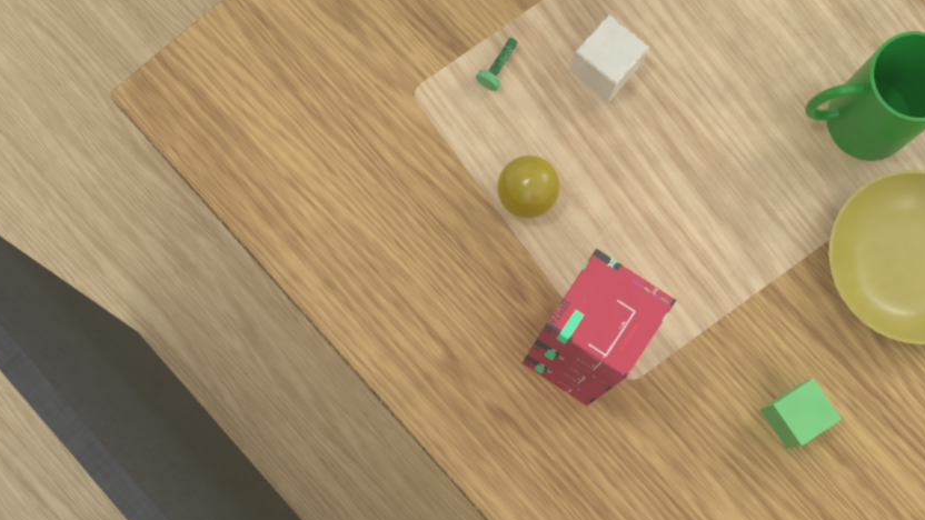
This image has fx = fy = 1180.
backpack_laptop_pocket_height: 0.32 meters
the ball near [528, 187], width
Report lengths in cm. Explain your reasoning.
Distance ≈ 104.2 cm
Edge pixels: (497, 187), (559, 187)
Span in pixels = 559 - 497 = 62 px
Real span = distance * span in pixels / focal length = 104.2 * 62 / 1180 = 5.5 cm
